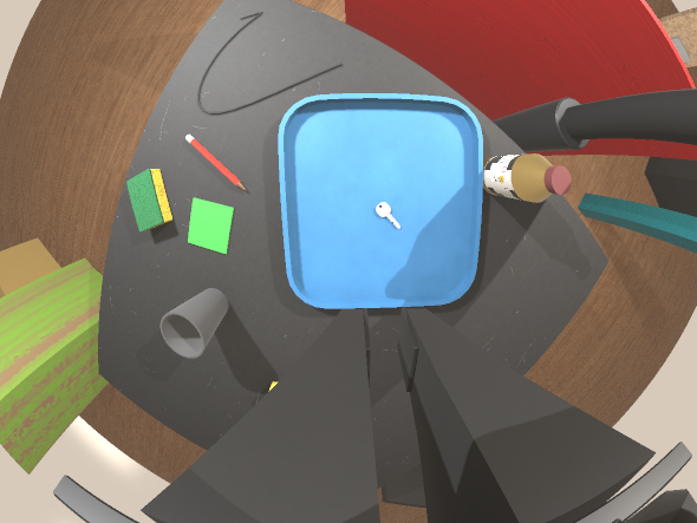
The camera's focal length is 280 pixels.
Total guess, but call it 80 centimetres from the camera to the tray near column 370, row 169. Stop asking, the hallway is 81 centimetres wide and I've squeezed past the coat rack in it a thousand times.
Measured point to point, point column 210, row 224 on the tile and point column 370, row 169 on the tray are 25 centimetres apart.
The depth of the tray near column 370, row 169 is 35 centimetres.
